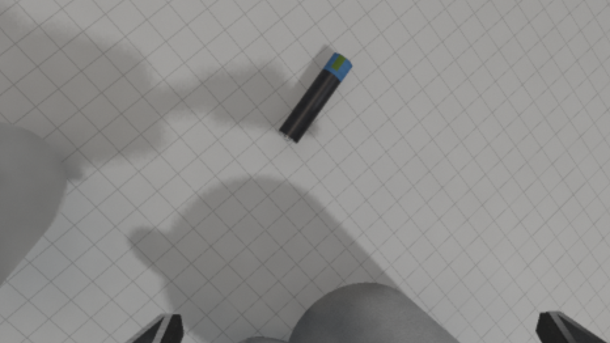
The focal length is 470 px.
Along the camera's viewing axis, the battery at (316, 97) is 20.5 centimeters out.
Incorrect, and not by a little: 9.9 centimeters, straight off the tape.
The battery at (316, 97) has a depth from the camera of 9.9 centimeters.
